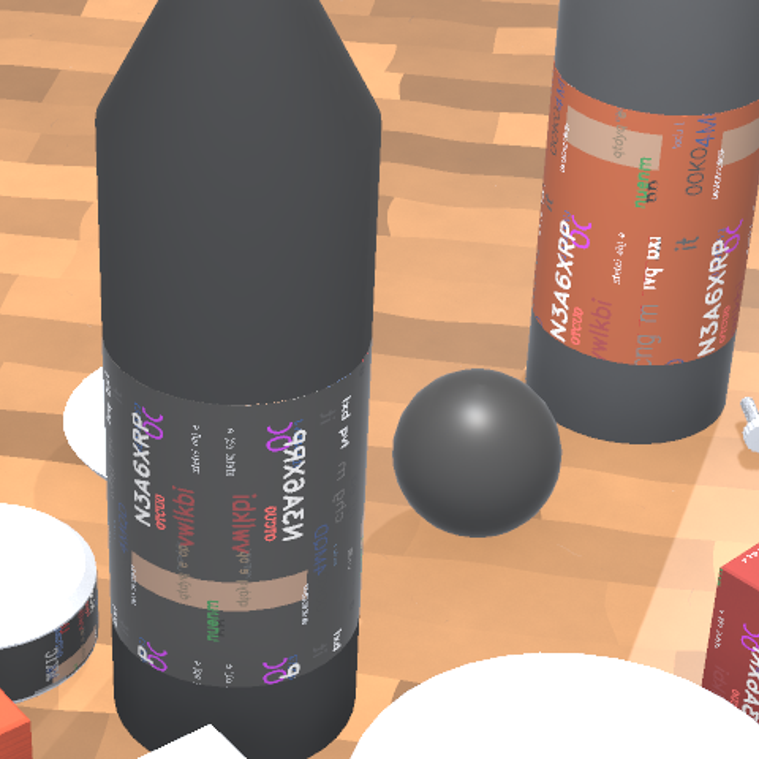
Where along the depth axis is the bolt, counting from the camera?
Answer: 945 mm
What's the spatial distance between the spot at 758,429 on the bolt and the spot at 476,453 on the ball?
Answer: 154 mm
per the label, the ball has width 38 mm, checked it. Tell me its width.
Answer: 38 mm
